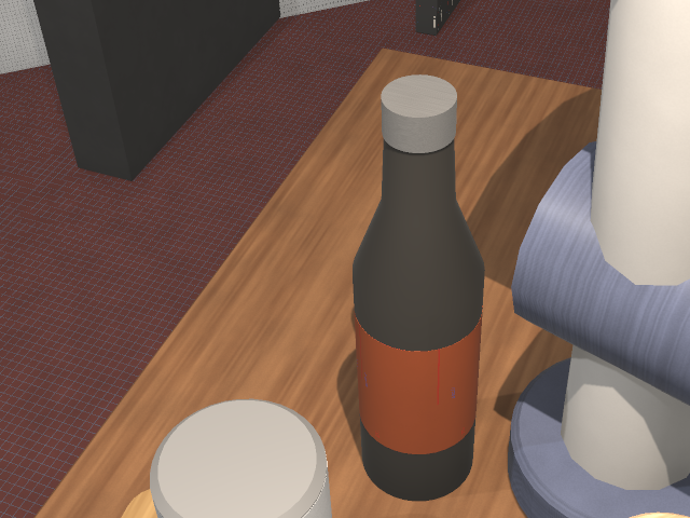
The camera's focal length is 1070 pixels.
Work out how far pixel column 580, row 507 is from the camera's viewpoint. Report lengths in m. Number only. 0.506
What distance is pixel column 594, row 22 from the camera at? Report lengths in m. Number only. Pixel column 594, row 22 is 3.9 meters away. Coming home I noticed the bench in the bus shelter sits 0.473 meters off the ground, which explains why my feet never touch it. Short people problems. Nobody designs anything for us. 3.9
